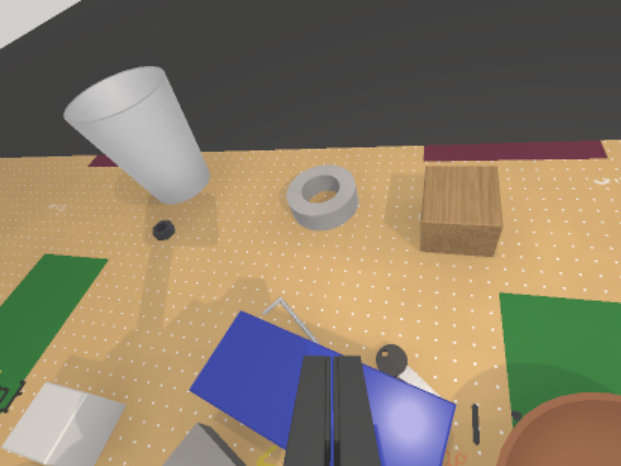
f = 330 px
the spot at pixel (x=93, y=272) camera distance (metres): 0.3
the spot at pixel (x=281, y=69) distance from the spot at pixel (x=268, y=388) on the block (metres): 2.024
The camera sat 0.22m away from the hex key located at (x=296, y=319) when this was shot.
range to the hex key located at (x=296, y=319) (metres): 0.22
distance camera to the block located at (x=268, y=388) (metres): 0.156
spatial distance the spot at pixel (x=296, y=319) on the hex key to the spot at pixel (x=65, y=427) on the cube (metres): 0.133
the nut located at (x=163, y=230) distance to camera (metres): 0.298
